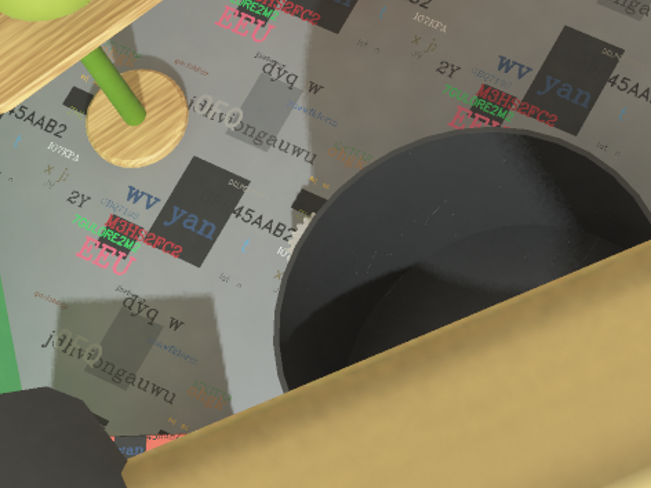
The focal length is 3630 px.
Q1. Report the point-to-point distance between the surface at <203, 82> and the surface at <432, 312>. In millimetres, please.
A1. approx. 196 mm

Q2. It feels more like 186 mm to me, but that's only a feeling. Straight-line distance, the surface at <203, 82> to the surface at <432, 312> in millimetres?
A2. approx. 196 mm

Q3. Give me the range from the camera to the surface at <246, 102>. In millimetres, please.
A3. approx. 1968 mm

